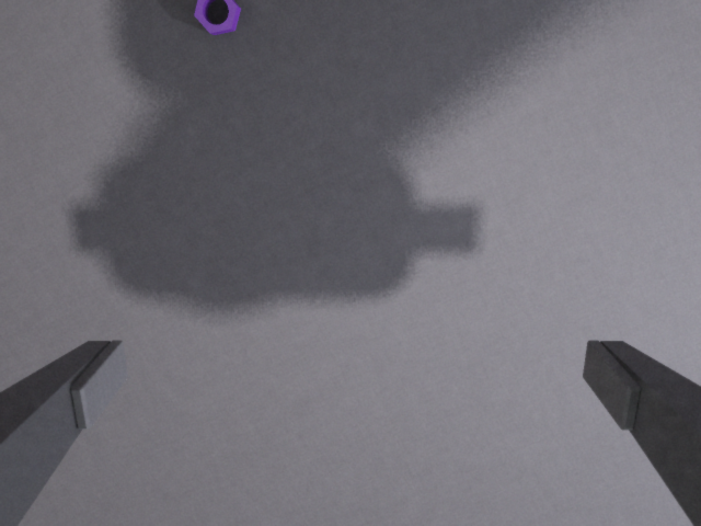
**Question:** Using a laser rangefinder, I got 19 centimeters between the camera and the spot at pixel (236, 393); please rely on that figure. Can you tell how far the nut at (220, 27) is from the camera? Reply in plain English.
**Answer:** It's 15.3 centimeters away.

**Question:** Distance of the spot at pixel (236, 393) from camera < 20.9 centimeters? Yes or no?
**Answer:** Yes.

